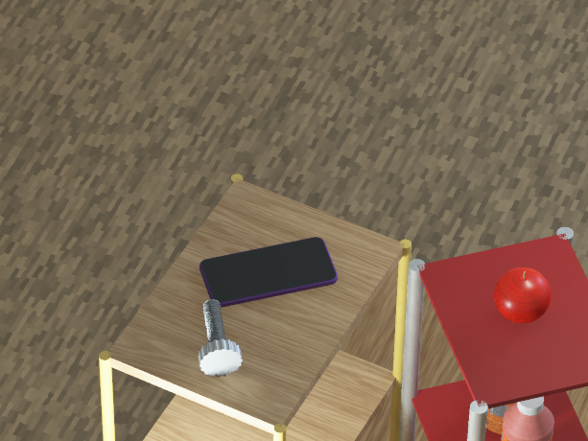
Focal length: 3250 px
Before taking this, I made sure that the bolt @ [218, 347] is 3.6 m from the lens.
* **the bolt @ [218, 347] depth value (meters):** 3.6
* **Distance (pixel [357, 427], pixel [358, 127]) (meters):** 1.9
